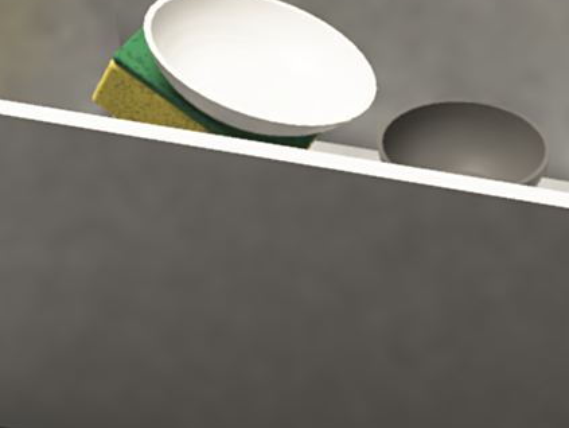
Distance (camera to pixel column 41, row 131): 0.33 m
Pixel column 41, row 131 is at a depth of 0.33 m.
